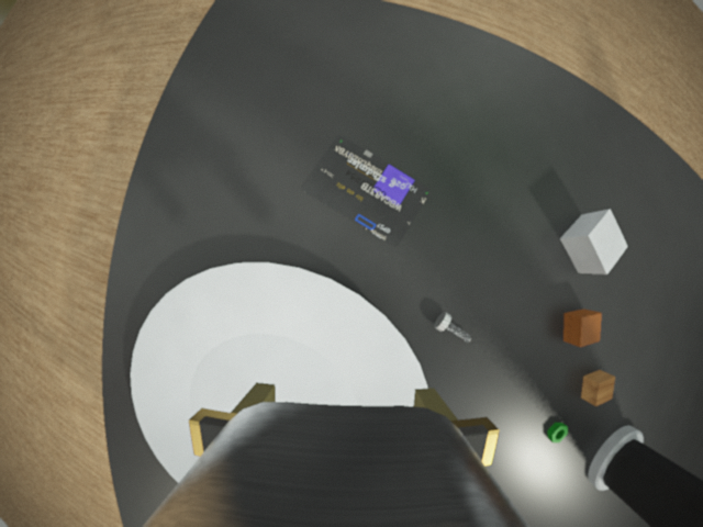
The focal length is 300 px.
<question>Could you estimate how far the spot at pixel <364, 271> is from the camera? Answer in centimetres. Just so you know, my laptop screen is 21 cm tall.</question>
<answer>22.9</answer>
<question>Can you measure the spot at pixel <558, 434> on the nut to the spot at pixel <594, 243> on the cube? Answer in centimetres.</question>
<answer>19.6</answer>
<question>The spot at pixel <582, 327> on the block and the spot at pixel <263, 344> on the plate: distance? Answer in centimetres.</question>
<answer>26.6</answer>
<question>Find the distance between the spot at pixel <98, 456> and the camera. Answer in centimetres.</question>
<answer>88.6</answer>
